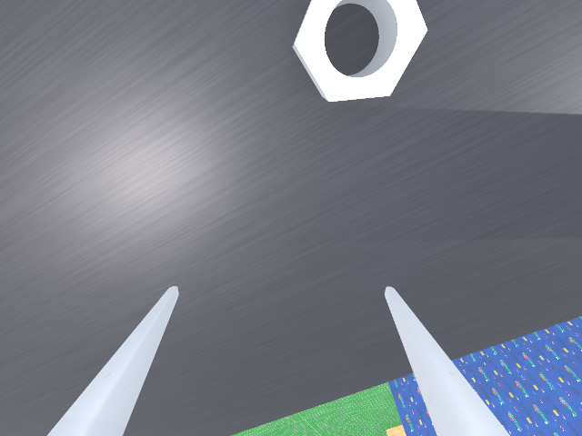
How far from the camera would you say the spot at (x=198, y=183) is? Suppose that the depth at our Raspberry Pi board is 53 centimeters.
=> Approximately 14 centimeters
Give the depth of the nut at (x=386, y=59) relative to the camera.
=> Approximately 10 centimeters
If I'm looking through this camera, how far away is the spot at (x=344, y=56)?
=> Approximately 11.6 centimeters
